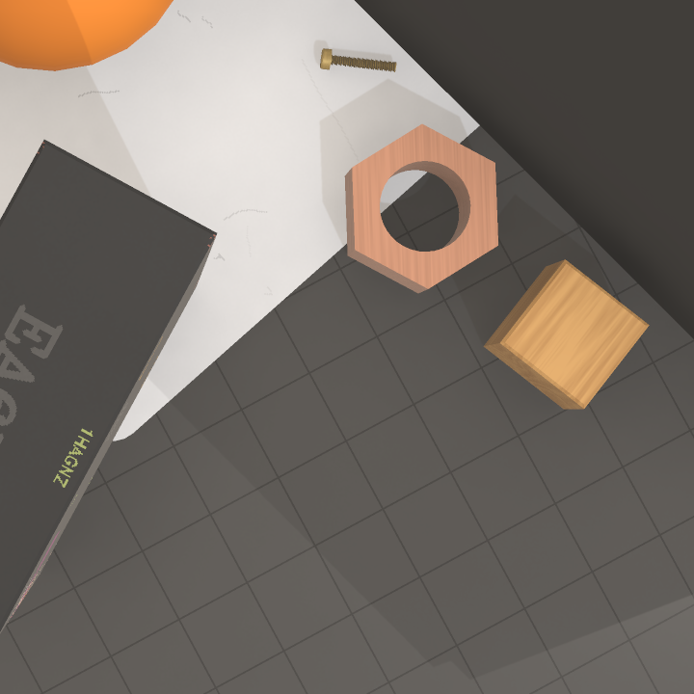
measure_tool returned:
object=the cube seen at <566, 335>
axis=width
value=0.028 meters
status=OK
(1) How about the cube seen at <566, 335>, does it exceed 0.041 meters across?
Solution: no
